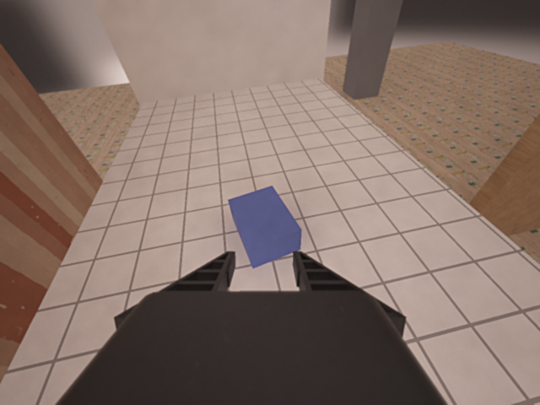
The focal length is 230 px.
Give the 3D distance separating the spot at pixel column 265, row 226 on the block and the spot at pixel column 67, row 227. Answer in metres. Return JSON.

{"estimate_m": 0.665}

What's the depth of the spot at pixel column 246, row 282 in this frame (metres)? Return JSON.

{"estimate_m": 0.252}

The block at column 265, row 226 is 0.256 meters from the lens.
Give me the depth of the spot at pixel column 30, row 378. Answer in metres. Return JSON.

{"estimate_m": 0.201}

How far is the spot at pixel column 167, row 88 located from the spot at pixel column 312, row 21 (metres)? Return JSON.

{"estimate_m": 0.436}

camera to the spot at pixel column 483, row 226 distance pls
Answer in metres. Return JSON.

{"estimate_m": 0.284}

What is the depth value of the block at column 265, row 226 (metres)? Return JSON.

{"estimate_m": 0.256}

